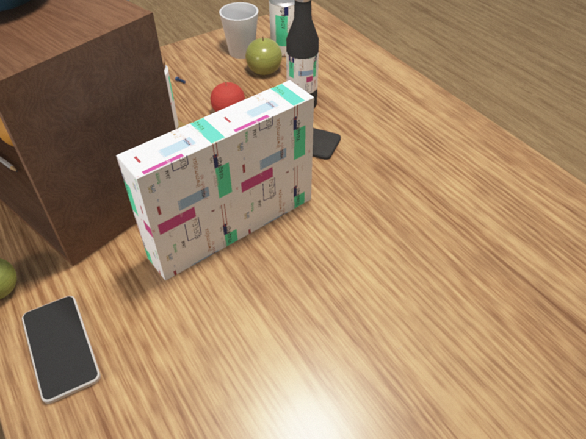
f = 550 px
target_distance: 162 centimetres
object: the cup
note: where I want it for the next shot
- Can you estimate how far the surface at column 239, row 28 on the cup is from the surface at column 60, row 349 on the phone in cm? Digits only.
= 74.8
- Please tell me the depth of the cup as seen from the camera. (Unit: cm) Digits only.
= 116.1
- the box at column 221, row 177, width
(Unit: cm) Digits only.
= 27.8
